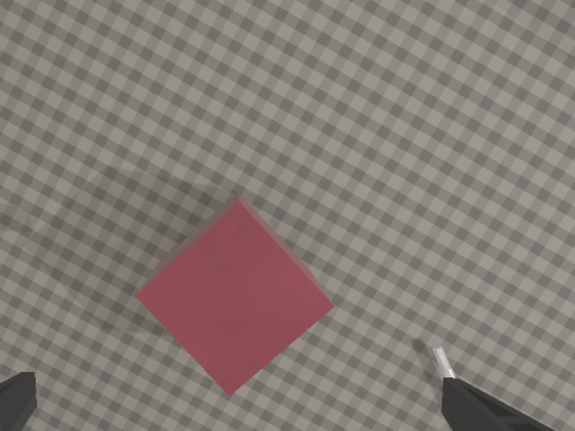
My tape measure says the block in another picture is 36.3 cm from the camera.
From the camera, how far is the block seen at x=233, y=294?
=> about 15.4 cm
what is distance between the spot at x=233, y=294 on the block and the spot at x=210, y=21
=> about 11.2 cm
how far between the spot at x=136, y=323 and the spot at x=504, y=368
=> about 16.2 cm
